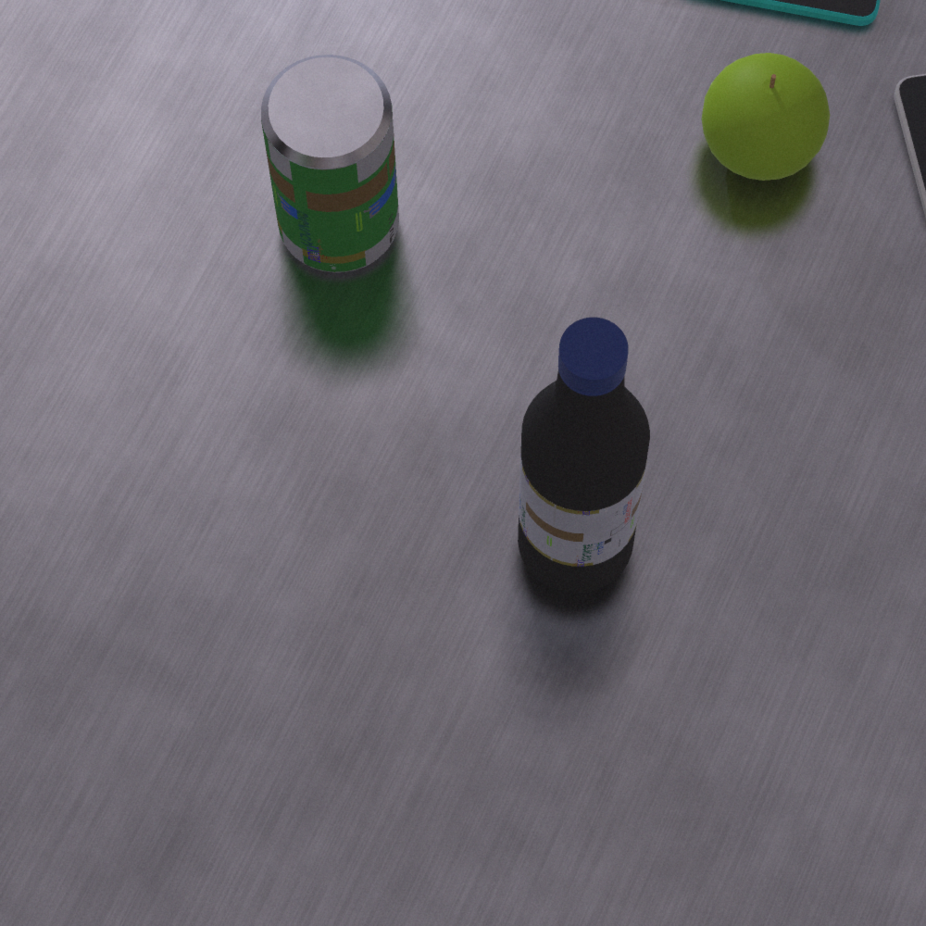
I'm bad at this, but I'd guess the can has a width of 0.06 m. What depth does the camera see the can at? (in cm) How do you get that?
Physical size: about 6.4 cm
Endpoints: (269, 167), (394, 159)
Apparent size = sqrt((394 - 269)^2 + (167 - 159)^2) = 125 px
Focal length: about 2520 px
Distance = focal length * physical size / apparent size = 2520 * 6.4 / 125 = 129.0 cm
